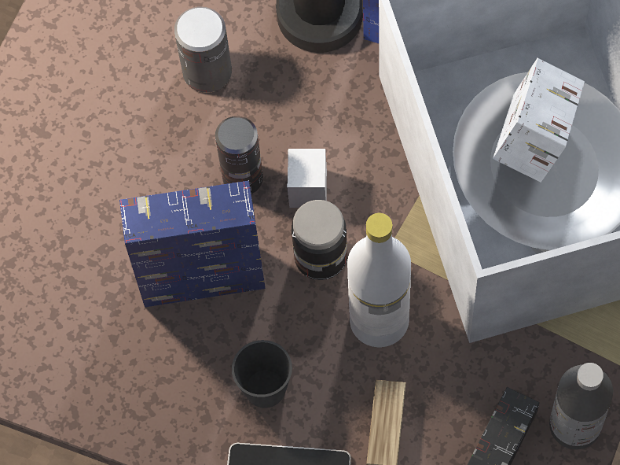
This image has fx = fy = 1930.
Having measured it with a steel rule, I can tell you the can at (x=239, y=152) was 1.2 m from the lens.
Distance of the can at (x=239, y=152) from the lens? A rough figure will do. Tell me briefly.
Along the camera's viewing axis, the can at (x=239, y=152) is 1.2 m out.

